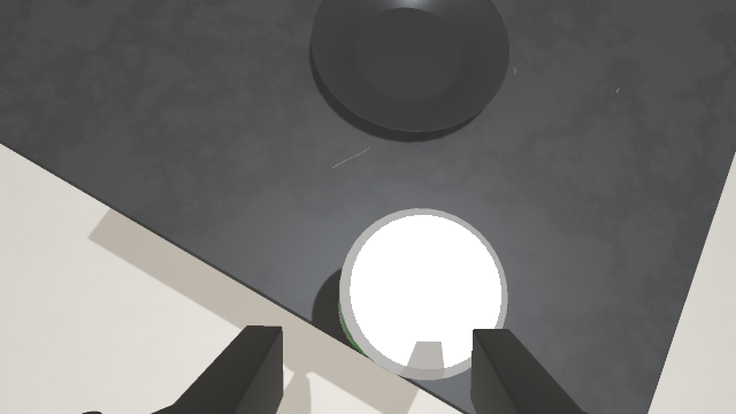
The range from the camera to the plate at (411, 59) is 0.34 m.
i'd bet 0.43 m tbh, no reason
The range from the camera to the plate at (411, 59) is 0.34 m.
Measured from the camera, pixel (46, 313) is 1.03 m away.
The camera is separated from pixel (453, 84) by 0.33 m.
